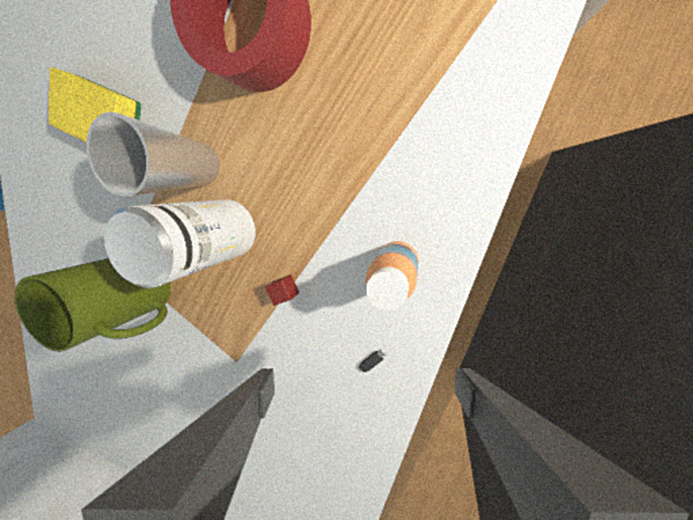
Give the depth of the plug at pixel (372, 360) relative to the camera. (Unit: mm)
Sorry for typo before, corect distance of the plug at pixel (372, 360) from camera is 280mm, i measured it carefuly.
280mm
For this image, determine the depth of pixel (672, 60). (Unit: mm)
About 610mm
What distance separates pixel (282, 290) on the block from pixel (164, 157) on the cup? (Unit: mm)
About 140mm
